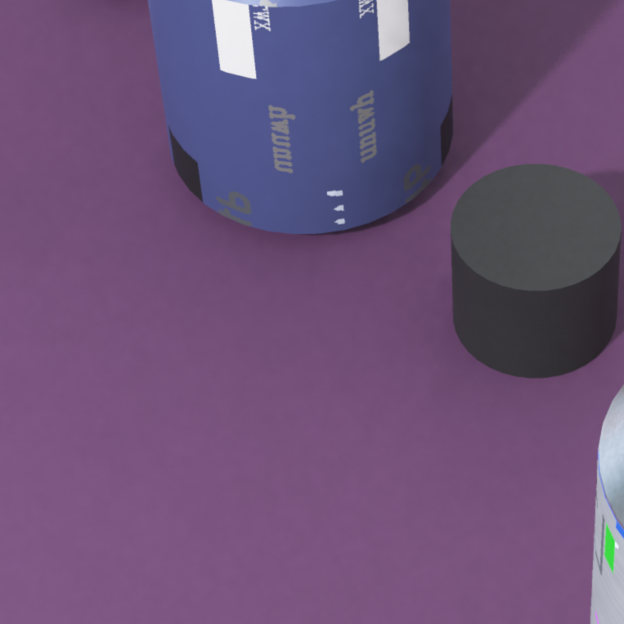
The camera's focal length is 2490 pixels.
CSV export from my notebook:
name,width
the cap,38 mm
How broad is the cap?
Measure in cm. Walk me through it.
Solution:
True size = 3.8 cm (from the question)
So the width is 3.8 cm.
